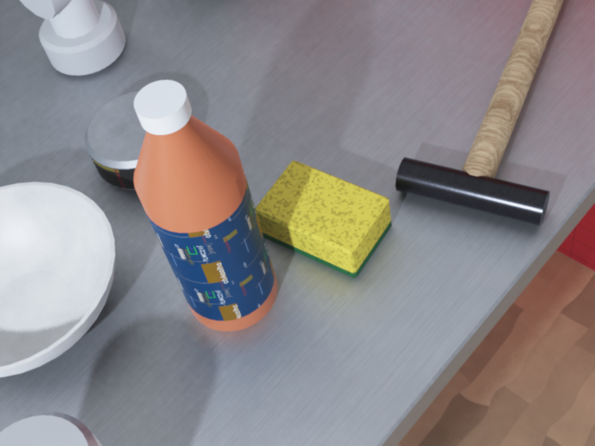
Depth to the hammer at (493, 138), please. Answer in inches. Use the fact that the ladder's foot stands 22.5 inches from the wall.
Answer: 27 inches.
